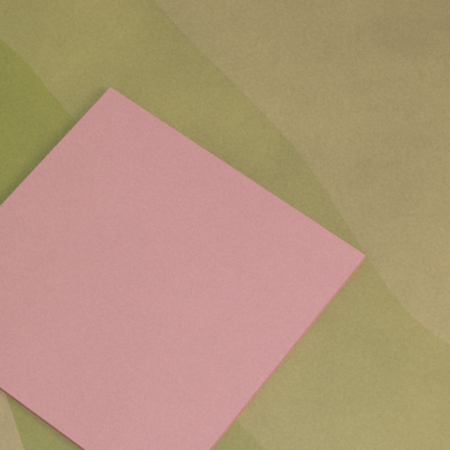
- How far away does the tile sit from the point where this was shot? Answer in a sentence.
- It's about 0.405 m away.
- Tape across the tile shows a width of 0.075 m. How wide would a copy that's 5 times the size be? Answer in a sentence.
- Going by the figure you gave, it's 0.375 m.
